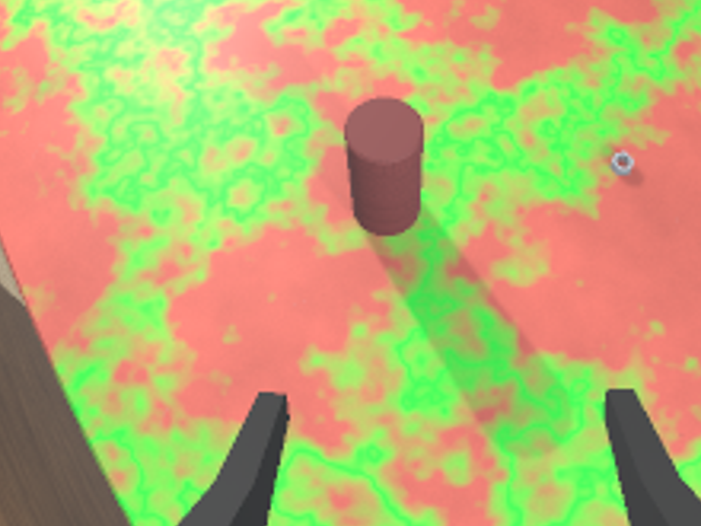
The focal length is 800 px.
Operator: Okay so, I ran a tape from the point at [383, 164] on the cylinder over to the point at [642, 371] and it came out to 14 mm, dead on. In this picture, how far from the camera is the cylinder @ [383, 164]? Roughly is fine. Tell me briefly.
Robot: Depth: 29 cm.
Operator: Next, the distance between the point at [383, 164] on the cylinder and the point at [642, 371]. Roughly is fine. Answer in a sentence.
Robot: 14 mm can't be right. It looks like about 14 cm.
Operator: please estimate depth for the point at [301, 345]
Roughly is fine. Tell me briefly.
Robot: Close to 33 cm.
